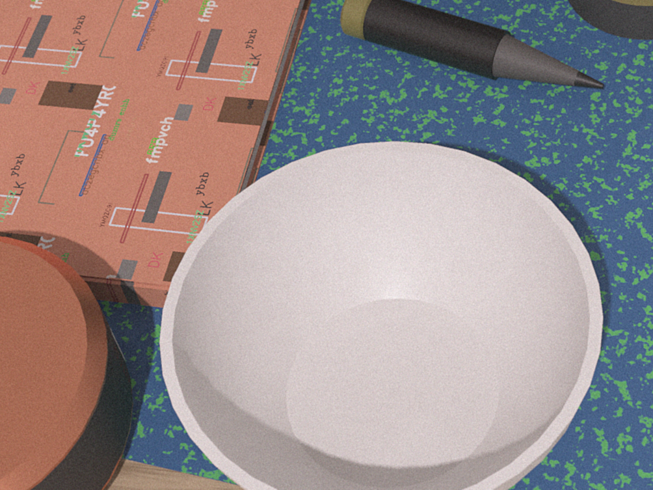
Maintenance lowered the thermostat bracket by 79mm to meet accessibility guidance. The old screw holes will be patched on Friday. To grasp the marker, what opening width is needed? 15mm
